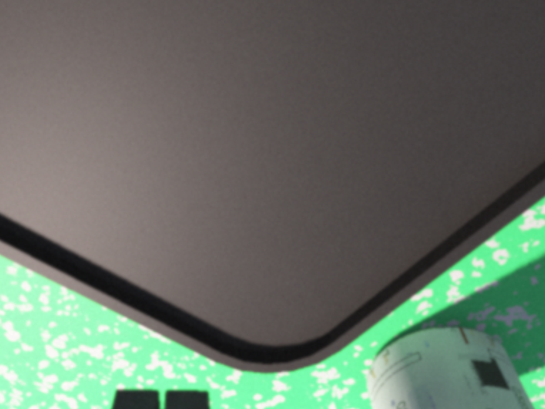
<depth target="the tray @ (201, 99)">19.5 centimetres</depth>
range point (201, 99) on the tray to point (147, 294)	9.3 centimetres
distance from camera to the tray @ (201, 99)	19.5 centimetres
